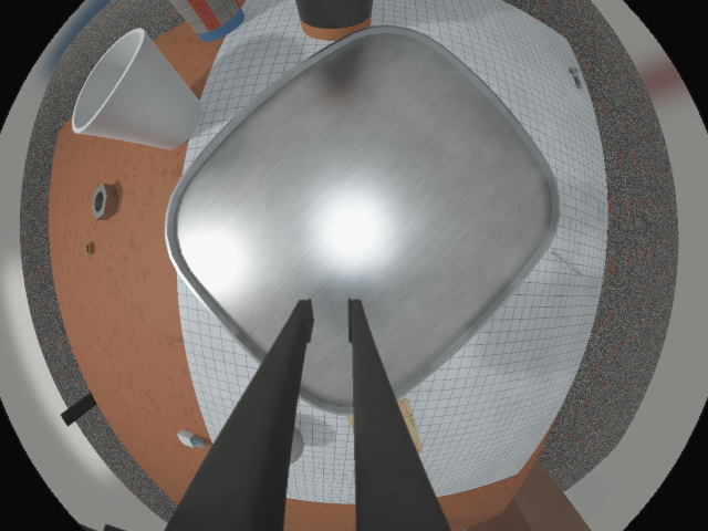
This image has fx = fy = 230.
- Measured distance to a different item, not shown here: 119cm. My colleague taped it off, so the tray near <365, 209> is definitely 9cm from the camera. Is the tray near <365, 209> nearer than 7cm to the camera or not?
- no
